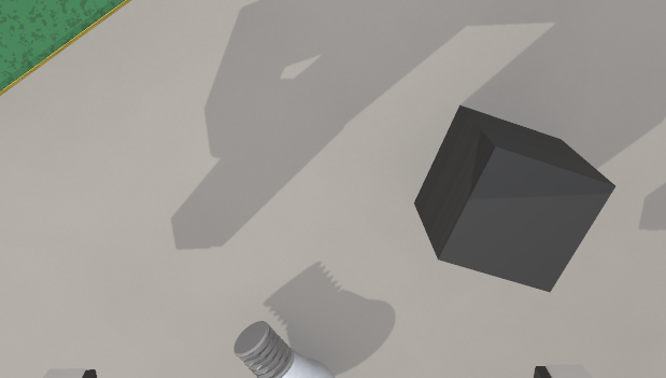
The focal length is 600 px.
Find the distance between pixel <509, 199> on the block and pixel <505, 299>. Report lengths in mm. 55 mm
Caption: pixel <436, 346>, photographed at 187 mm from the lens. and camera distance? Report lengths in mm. 187 mm
